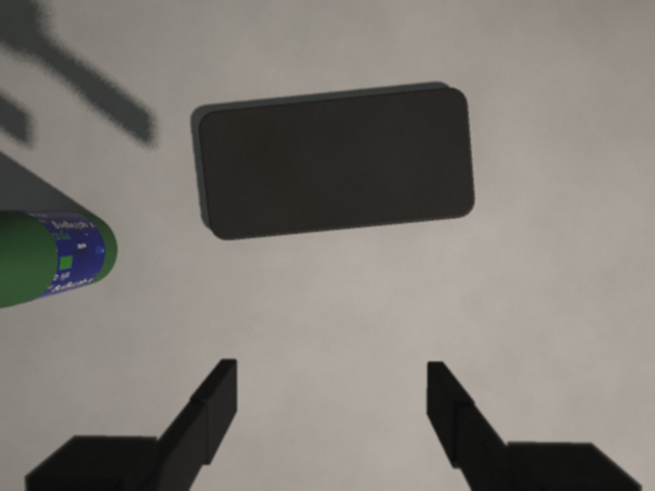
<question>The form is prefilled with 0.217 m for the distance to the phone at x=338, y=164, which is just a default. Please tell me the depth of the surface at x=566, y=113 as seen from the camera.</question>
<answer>0.264 m</answer>
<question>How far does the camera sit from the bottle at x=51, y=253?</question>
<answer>0.207 m</answer>
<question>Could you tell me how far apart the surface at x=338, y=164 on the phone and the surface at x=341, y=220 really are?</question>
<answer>0.033 m</answer>
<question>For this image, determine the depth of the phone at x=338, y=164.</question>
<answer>0.259 m</answer>
